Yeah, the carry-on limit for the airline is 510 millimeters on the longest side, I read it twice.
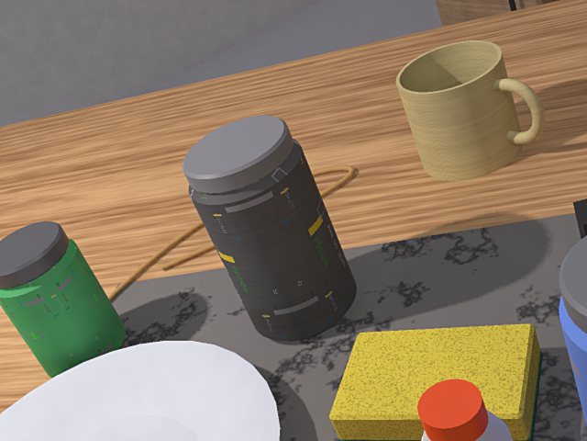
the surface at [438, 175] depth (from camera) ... 734 millimeters.
